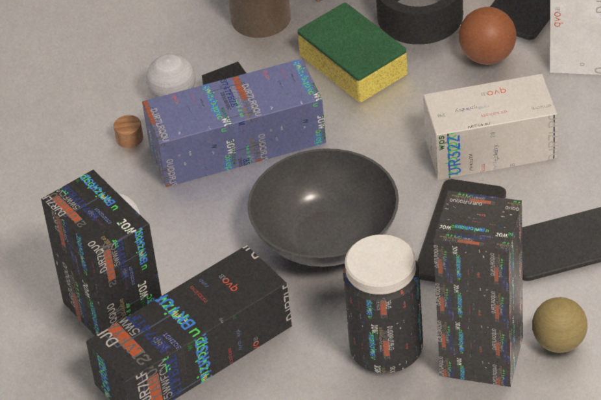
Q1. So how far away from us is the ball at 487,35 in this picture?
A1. 2.65 m

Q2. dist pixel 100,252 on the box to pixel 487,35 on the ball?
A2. 0.58 m

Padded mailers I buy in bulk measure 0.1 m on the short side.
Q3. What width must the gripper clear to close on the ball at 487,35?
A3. 0.06 m

